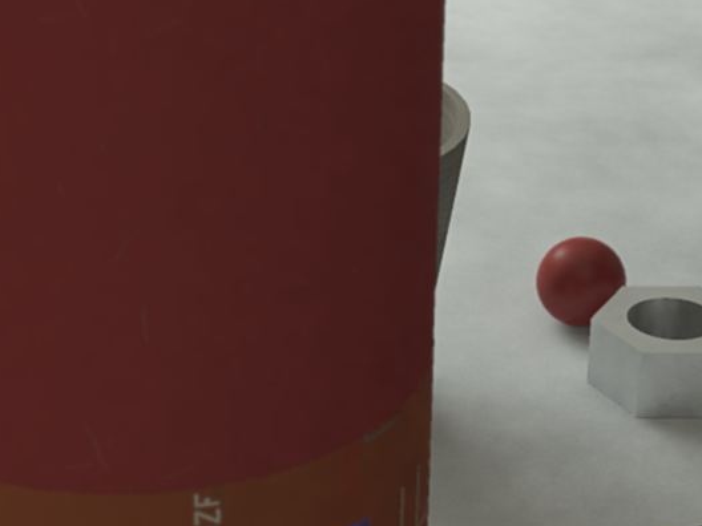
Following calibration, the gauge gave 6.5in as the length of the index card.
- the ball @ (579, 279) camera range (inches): 25.6
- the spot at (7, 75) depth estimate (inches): 10.6
